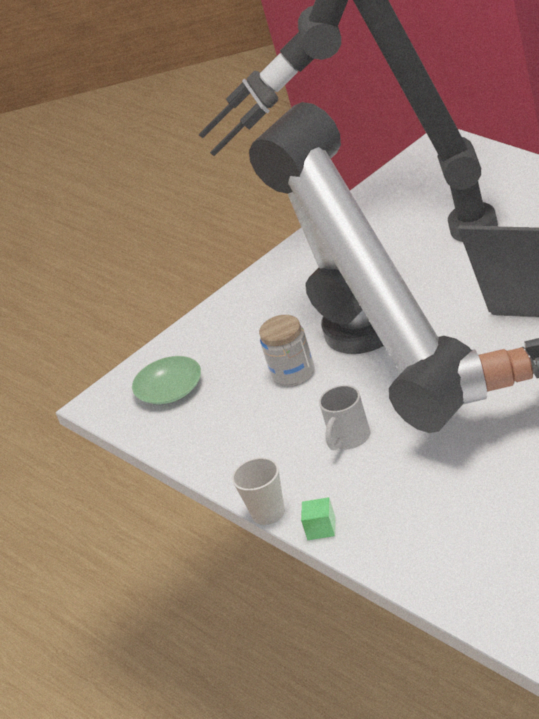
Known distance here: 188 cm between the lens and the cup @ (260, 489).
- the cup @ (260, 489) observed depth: 188 cm.
